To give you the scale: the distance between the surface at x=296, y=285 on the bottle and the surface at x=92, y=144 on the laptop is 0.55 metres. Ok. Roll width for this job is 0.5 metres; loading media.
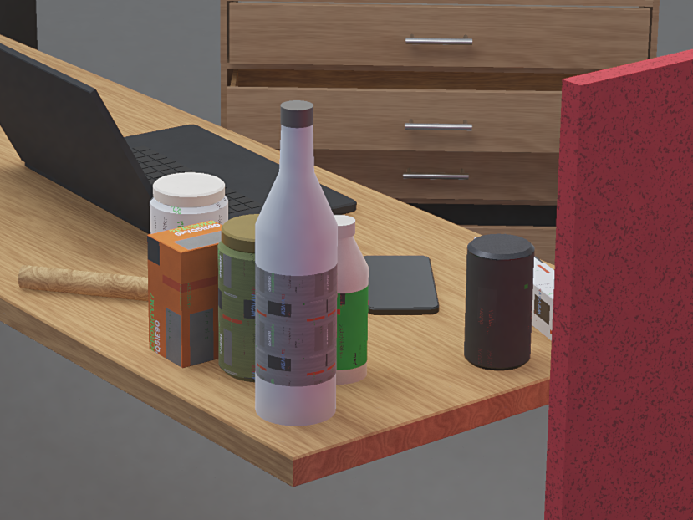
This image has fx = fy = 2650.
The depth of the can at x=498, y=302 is 2.57 metres.
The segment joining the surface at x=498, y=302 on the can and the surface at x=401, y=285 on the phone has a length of 0.24 metres.
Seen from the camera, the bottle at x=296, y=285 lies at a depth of 2.42 metres.
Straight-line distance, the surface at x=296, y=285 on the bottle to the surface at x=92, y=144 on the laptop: 0.55 metres.
